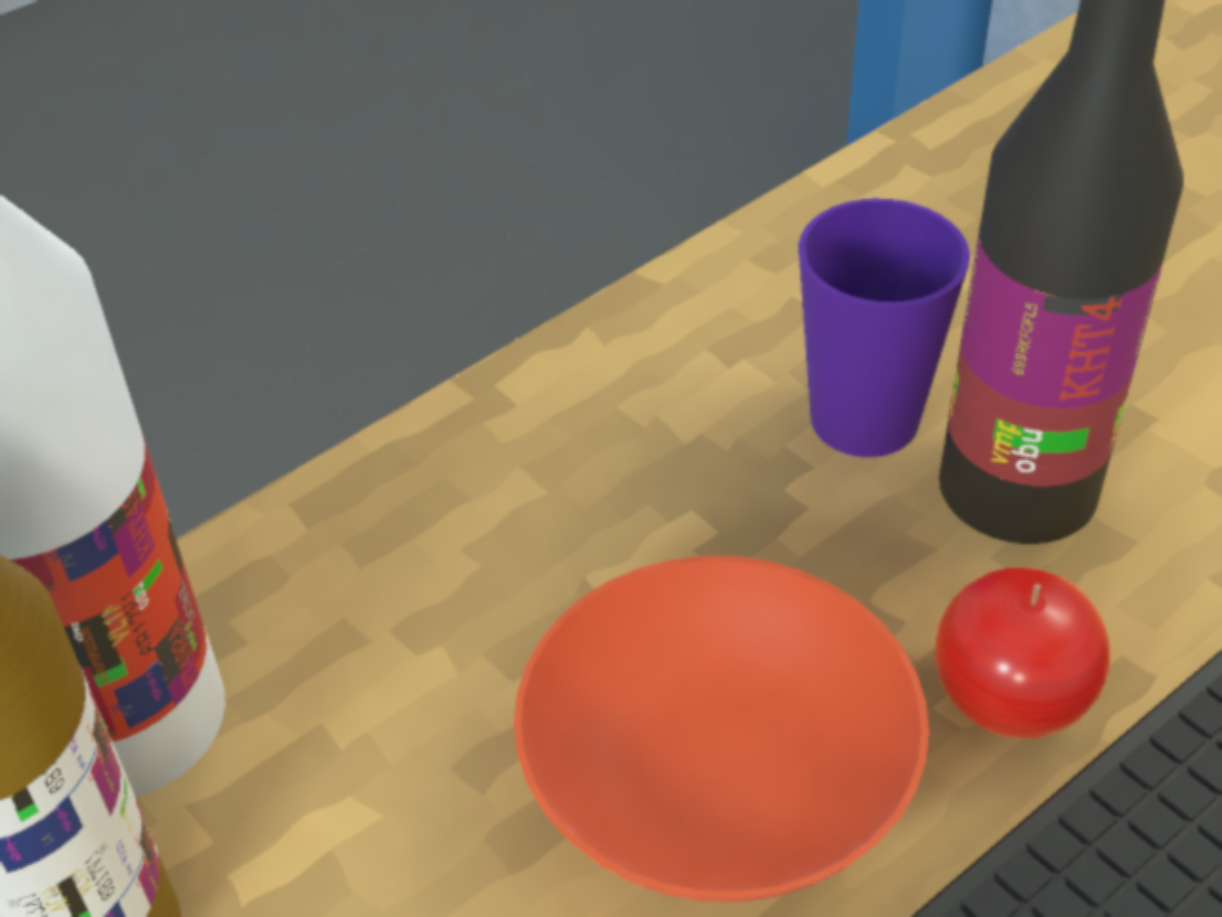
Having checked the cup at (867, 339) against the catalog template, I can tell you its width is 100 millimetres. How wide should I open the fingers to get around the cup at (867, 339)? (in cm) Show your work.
True size ≈ 10.0 cm (given)
Answer: 10.0 cm
